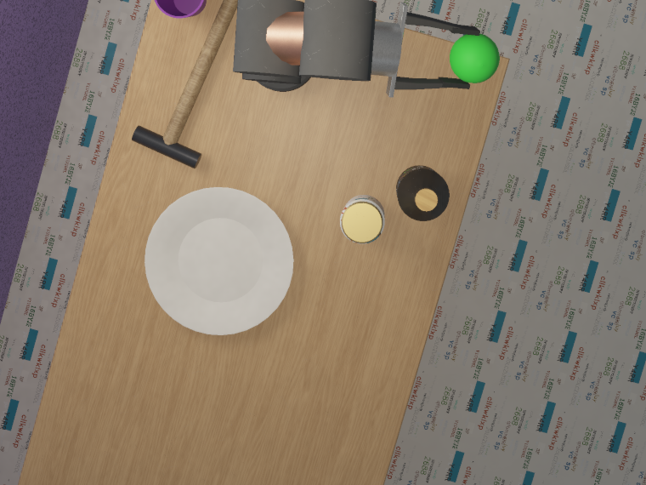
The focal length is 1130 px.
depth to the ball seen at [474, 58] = 4.8 ft
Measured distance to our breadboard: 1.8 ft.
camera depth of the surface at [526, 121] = 7.9 ft
